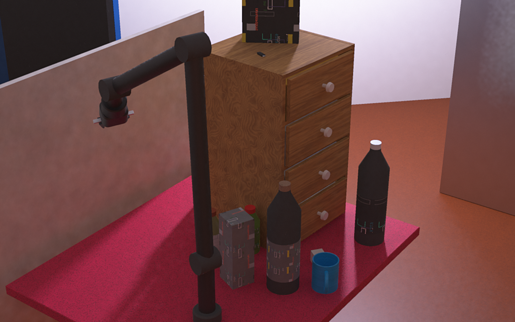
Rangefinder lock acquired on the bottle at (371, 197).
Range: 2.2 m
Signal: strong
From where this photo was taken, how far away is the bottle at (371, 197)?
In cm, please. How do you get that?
Distance from the camera ≈ 220.0 cm (your figure)
Answer: 220.0 cm
